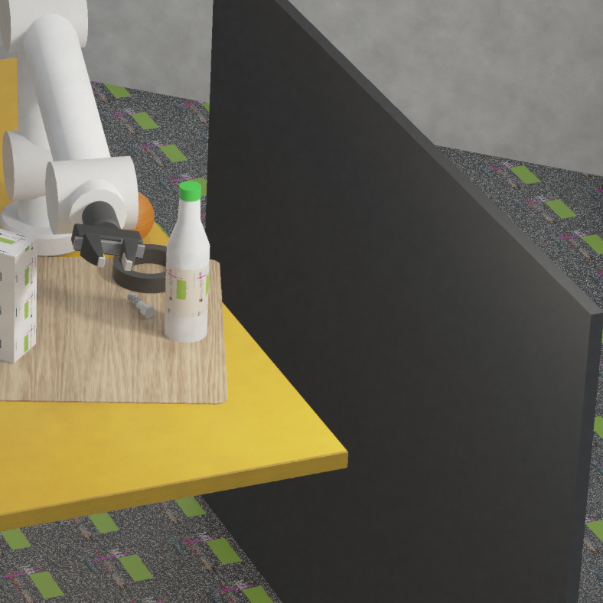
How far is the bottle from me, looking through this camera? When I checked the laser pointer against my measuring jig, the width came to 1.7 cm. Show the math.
Actual span ≈ 6.0 cm
Edges: (166, 261), (209, 262)
Span in the image = √((209 − 166)² + (262 − 261)²) = 43 px
Focal length ≈ 3850 px
Distance = focal length × actual span / span in the image = 3850 × 6.0 / 43 = 537.2 cm
